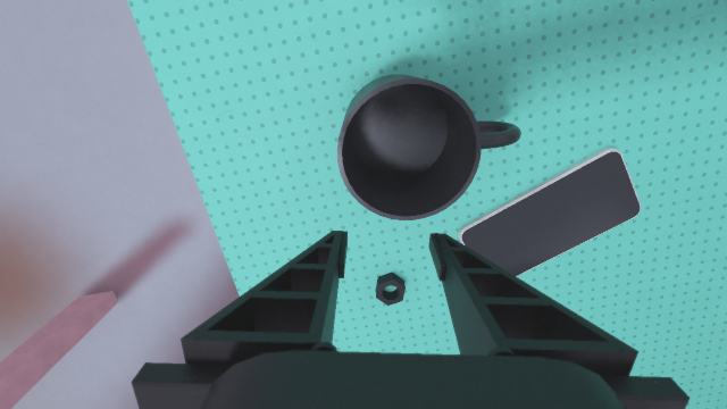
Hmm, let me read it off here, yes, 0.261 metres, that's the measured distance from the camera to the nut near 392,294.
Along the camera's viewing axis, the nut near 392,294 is 0.261 metres out.
